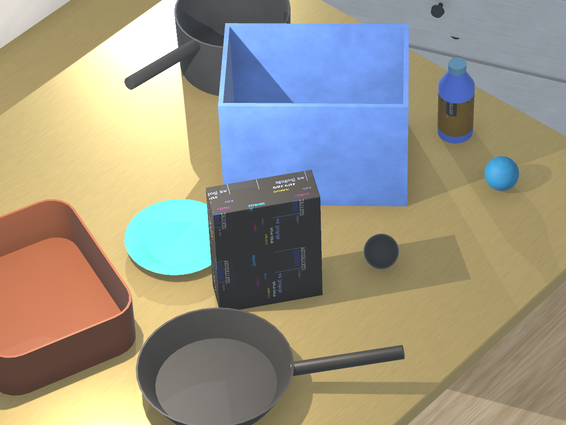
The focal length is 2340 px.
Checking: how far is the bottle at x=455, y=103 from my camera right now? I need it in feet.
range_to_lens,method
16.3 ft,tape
From what you told me, 16.3 ft.
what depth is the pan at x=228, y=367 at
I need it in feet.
15.1 ft.
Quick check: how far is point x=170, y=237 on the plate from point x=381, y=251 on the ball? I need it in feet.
Straight line: 1.5 ft.
